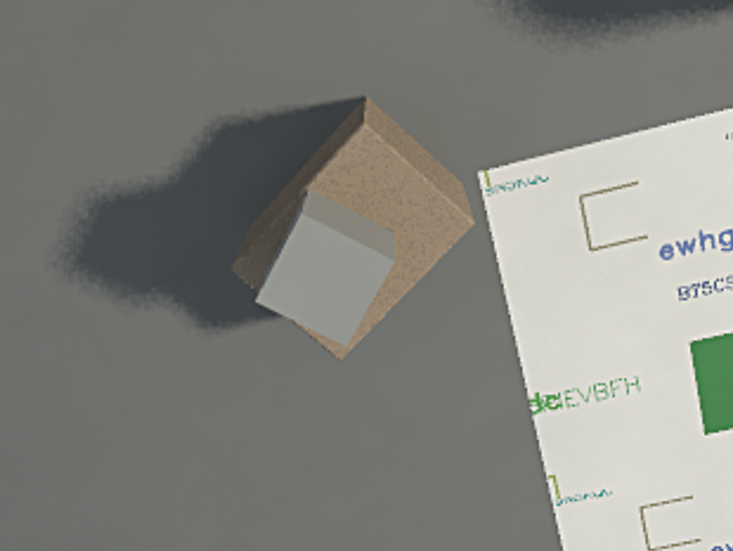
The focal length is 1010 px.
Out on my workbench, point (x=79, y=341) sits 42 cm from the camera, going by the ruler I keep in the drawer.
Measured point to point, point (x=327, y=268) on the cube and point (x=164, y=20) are 13 cm apart.
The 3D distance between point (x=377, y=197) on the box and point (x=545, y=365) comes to 13 cm.
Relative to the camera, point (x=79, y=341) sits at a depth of 42 cm.
